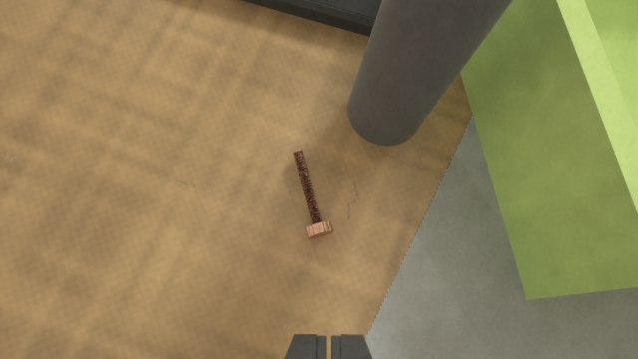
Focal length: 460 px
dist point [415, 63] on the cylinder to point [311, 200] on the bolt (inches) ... 1.9
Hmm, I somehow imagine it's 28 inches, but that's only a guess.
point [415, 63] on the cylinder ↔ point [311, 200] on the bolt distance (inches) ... 1.9
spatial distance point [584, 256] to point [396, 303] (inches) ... 1.8
